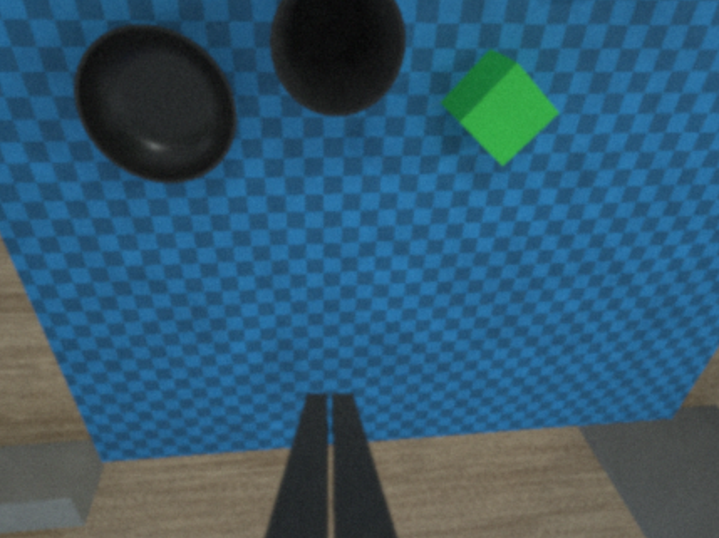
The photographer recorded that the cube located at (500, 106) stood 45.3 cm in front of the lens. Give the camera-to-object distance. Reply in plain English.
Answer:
I'll go with the given 45.3 cm.
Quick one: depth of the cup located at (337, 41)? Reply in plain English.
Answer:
That's 46 cm.
